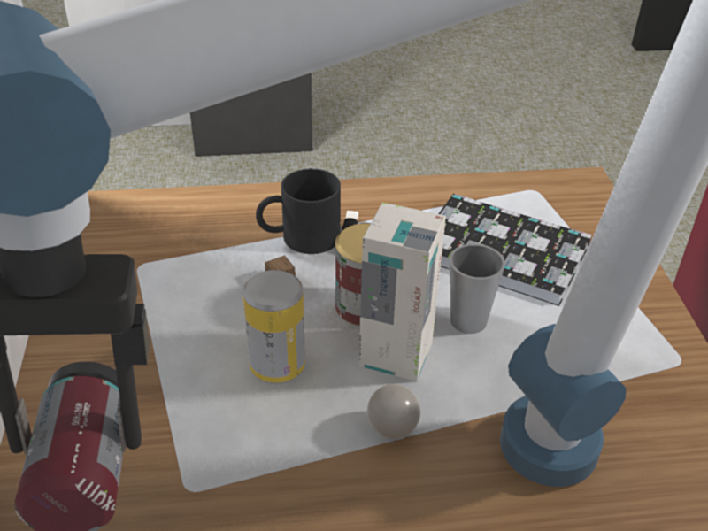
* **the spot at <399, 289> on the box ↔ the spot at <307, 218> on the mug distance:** 25.8 cm
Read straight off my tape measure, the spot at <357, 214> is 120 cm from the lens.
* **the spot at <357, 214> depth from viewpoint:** 120 cm
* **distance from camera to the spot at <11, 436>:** 57 cm
